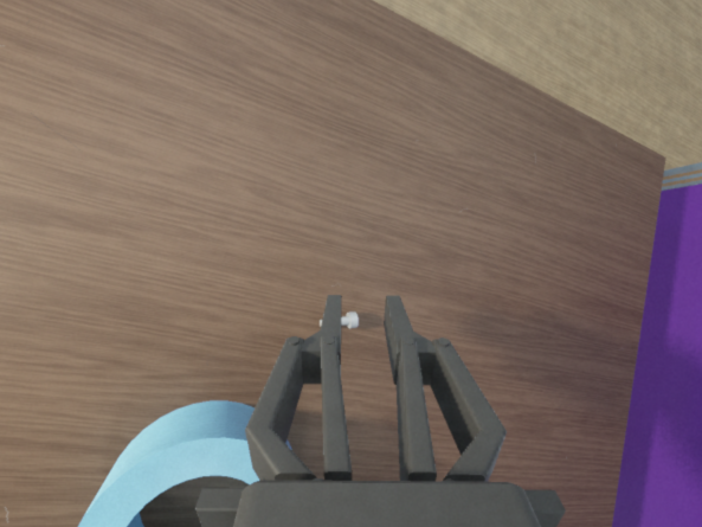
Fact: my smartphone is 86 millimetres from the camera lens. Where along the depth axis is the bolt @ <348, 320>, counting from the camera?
233 millimetres
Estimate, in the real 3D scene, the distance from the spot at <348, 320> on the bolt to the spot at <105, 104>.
201 millimetres
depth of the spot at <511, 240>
294 millimetres
